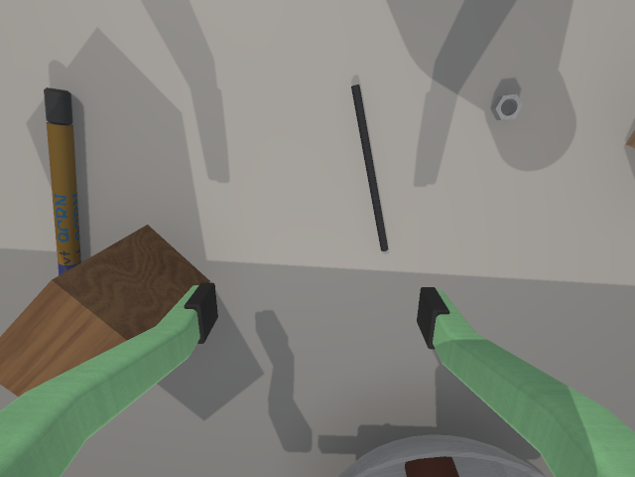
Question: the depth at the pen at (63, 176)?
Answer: 15.7 cm

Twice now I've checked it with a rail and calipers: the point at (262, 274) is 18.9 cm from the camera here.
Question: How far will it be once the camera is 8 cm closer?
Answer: 10.9 cm

